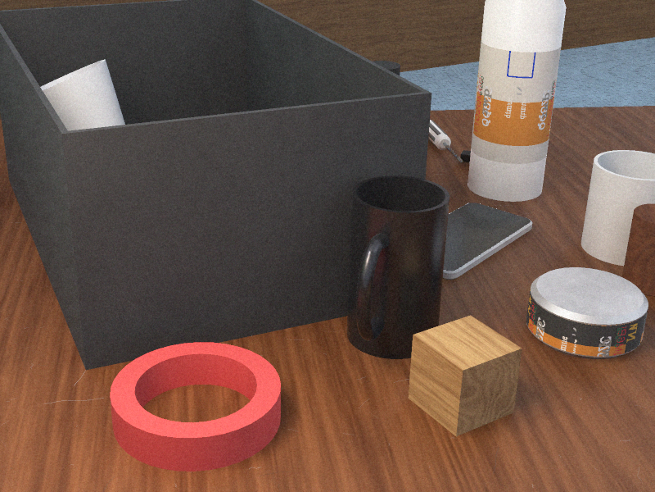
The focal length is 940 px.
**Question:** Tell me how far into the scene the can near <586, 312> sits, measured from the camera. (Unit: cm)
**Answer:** 66.6 centimetres

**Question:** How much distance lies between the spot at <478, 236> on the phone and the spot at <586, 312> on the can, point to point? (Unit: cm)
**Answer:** 19.1 centimetres

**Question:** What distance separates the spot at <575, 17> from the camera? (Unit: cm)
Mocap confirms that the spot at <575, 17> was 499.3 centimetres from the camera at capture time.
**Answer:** 499.3 centimetres

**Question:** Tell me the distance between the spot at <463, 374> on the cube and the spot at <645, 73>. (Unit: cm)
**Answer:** 442.3 centimetres

